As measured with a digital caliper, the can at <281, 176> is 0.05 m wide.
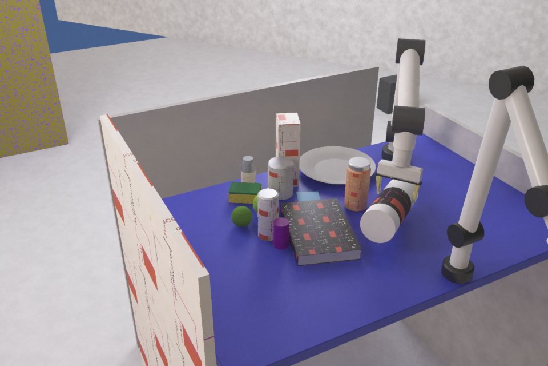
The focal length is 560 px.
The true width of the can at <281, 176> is 0.05 m.
